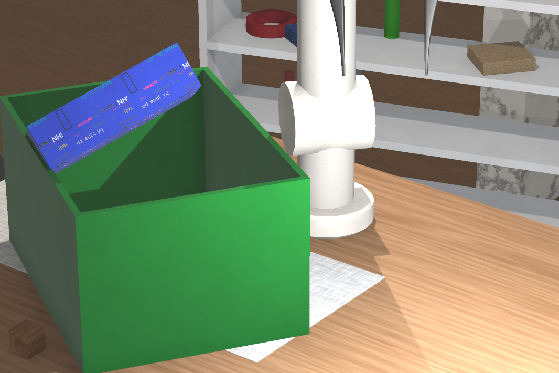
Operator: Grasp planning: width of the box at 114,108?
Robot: I'd say 0.2 ft.
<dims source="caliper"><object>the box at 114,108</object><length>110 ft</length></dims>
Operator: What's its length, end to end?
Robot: About 0.7 ft, going by the photo. Is 110 ft a typo?
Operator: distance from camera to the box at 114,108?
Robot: The depth is 8 ft.
